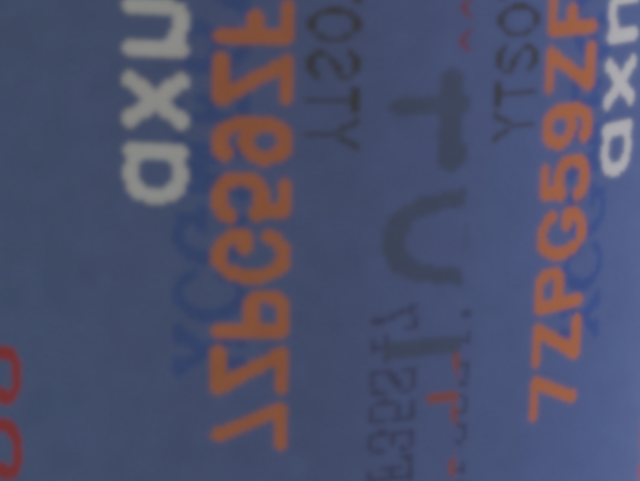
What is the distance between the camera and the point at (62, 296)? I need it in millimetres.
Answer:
Around 130 millimetres
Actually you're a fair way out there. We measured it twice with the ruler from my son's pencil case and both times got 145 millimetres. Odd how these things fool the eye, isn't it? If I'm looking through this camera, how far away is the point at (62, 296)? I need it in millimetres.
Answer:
145 millimetres
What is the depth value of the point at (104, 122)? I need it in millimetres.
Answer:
Around 141 millimetres
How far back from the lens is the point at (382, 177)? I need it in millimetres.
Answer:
Around 142 millimetres
